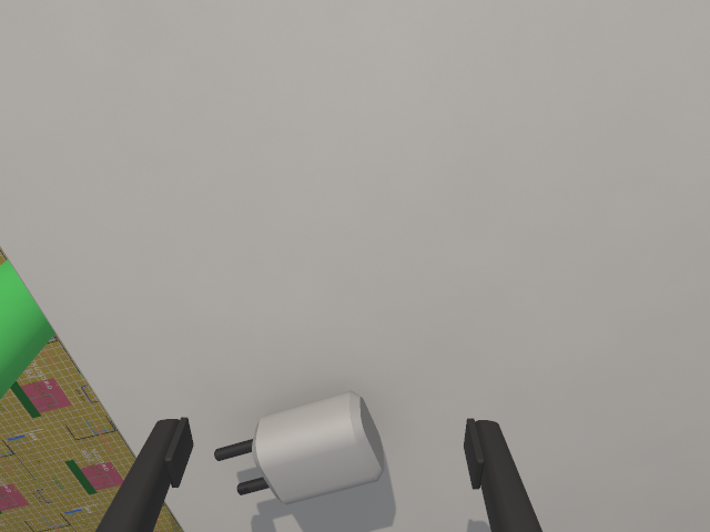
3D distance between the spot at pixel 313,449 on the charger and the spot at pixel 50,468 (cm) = 132.2
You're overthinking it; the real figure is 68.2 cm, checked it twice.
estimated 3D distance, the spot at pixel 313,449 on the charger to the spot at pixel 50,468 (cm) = 68.2
